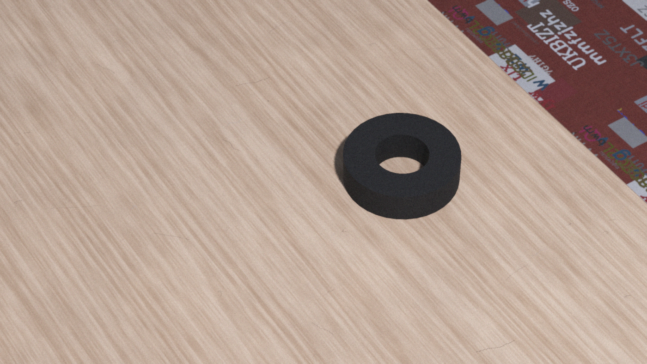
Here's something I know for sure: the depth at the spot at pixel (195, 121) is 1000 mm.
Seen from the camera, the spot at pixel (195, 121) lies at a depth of 1000 mm.
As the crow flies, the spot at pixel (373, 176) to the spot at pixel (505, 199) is 79 mm.
